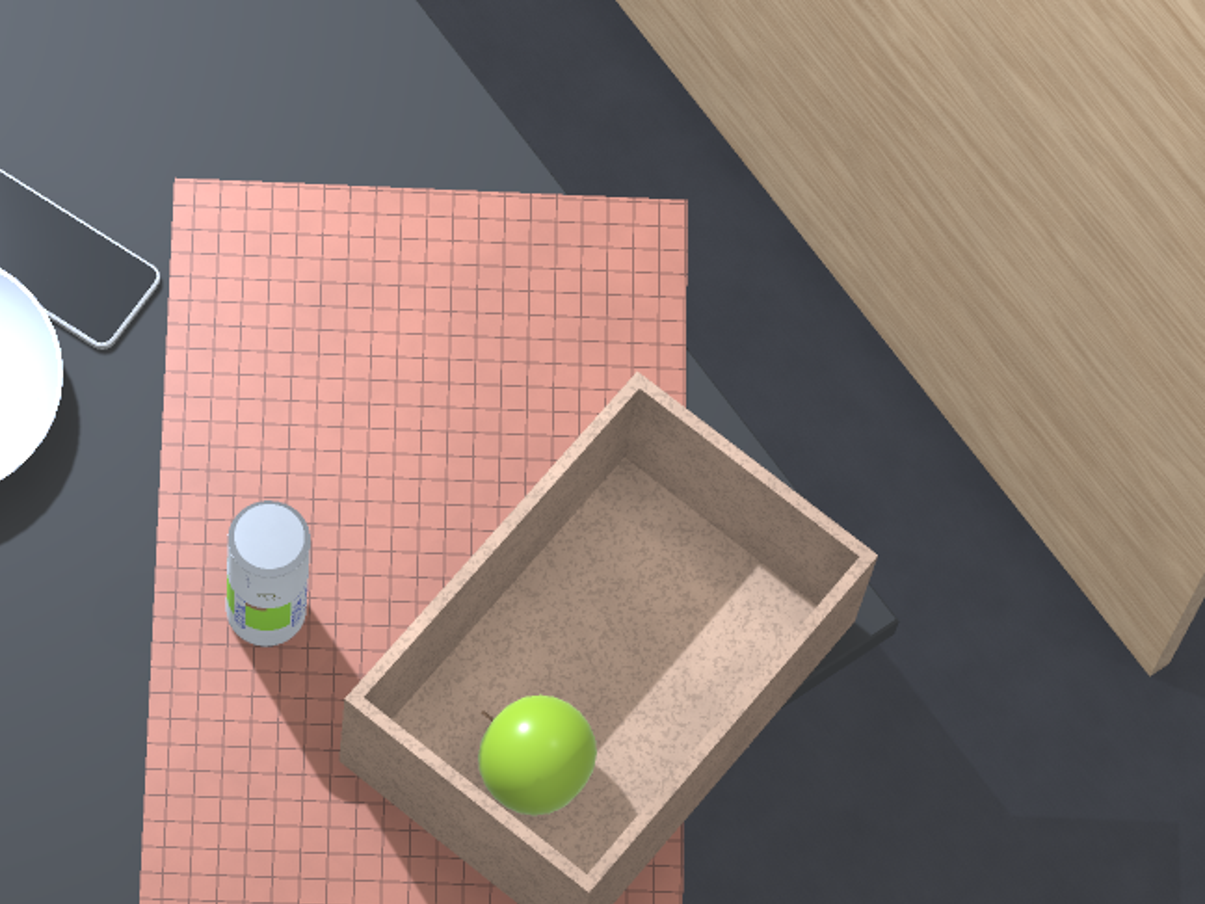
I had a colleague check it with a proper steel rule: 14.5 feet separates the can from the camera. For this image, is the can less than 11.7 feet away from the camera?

no

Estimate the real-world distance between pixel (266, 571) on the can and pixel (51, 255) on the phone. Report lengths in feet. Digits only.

1.6

